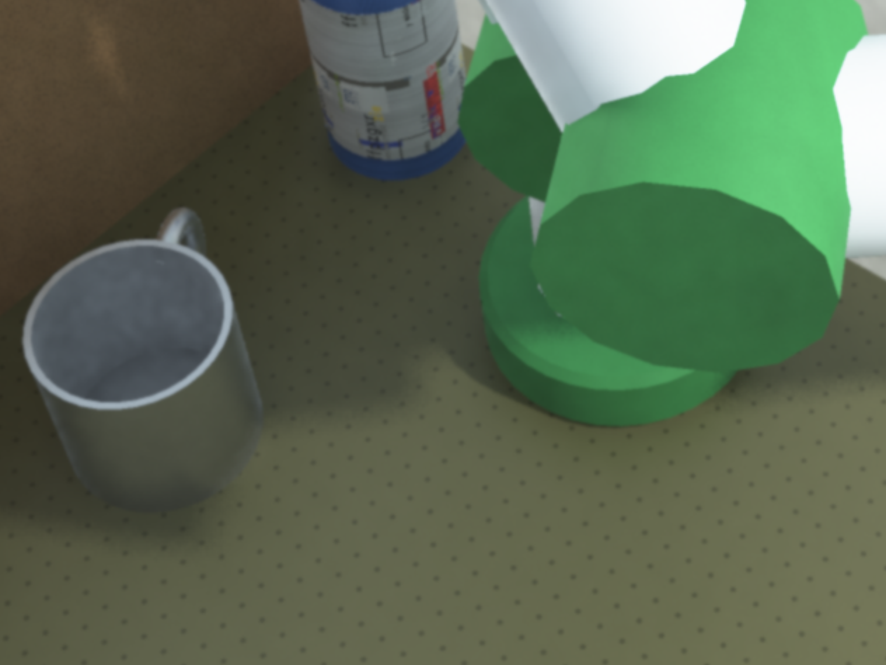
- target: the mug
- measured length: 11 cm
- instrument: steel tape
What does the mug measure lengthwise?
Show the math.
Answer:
Actual size = 11.0 cm (from the question)
So the length is 11.0 cm.
